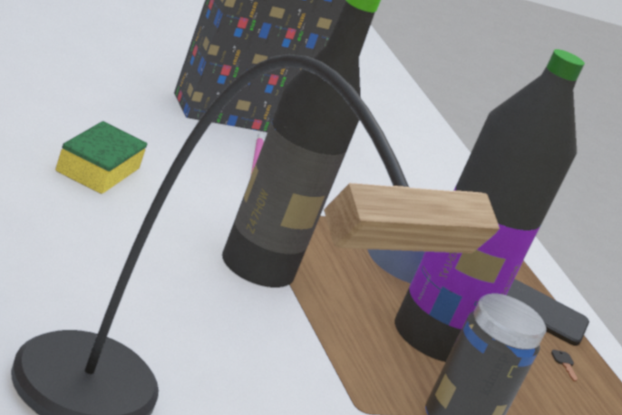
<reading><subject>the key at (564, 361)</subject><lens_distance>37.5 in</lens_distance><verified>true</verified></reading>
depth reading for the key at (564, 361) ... 37.5 in
